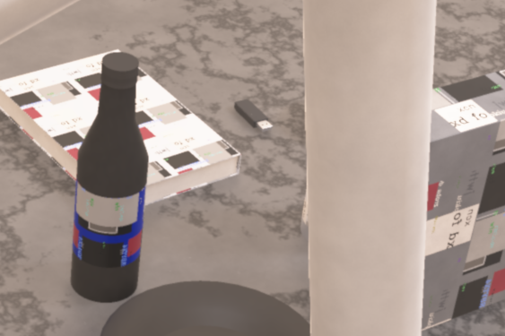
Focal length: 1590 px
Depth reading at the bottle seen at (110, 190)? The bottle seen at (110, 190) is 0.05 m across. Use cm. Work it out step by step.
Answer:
Actual size: about 5.0 cm, as given
Edges: (76, 175), (146, 179)
Size in pixels = sqrt((146 - 76)^2 + (179 - 175)^2) = 70 px
Distance = focal length * actual size / size in pixels = 1590 * 5.0 / 70 = 113.6 cm
